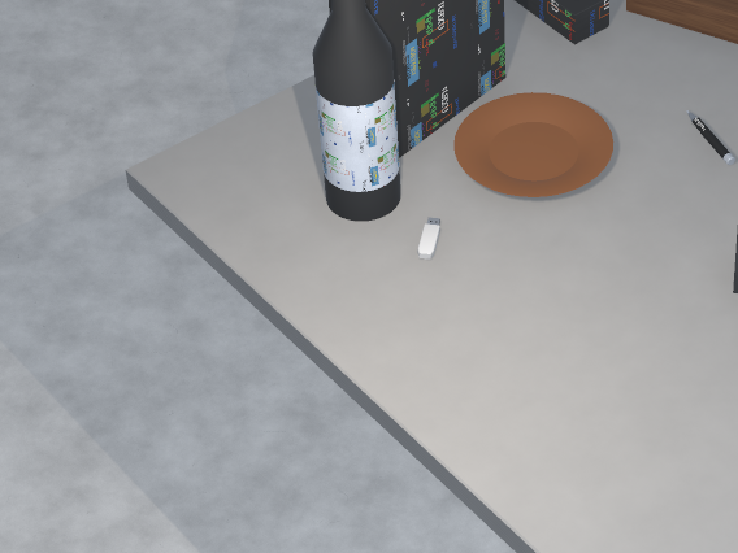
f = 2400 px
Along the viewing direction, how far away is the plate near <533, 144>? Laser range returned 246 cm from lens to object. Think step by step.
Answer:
Depth = 246.0 cm, as given
There's nothing to calculate: the depth is 246.0 cm.
